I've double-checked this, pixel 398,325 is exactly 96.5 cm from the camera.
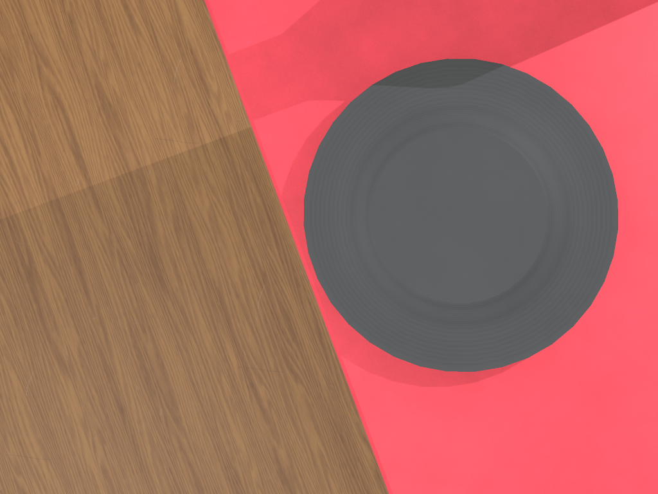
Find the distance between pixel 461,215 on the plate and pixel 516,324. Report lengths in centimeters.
about 9.3 cm
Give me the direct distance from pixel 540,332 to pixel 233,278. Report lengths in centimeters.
about 114.2 cm
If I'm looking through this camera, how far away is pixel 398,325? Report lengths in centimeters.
96.5 cm
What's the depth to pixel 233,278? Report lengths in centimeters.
about 206.2 cm
